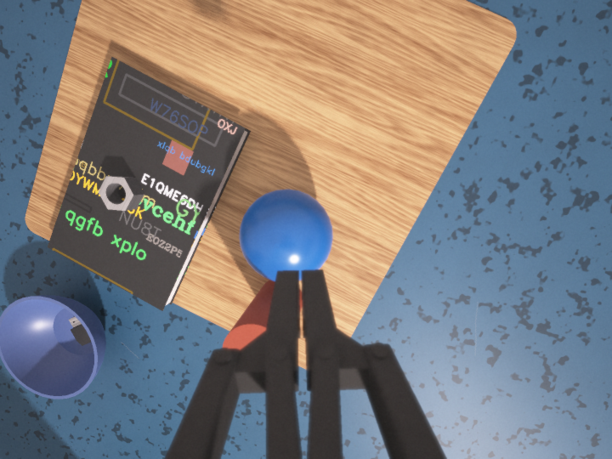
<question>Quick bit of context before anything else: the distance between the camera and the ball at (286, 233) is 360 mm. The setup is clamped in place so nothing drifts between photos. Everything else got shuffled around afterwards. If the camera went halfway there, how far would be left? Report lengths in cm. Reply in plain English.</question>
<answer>That comes to 18 cm.</answer>
